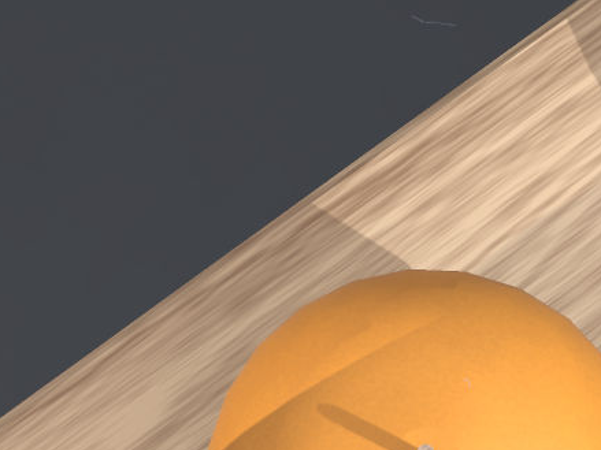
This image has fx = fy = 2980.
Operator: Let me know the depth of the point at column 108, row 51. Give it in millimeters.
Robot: approximately 1350 millimeters
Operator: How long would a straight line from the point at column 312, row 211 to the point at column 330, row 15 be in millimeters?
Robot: approximately 815 millimeters
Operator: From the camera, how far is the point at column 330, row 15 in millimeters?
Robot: approximately 1349 millimeters
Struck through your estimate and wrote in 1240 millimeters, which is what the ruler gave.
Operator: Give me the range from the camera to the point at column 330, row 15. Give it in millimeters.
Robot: 1240 millimeters
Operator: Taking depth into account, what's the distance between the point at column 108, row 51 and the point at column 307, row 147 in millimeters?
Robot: approximately 92 millimeters
